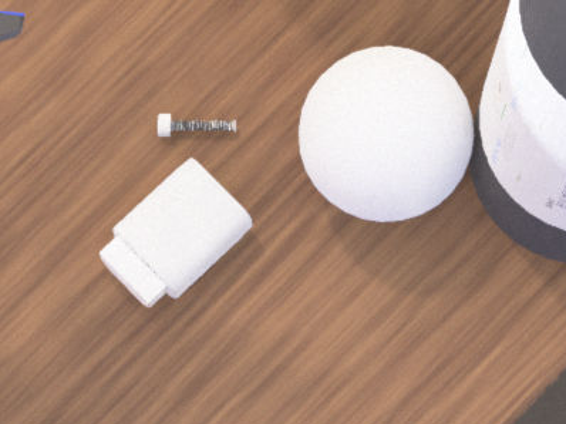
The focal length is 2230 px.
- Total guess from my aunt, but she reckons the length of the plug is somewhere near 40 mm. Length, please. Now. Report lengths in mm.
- It measures roughly 45 mm.
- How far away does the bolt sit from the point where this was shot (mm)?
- I'd estimate 751 mm.
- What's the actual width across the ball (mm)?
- Approximately 55 mm.
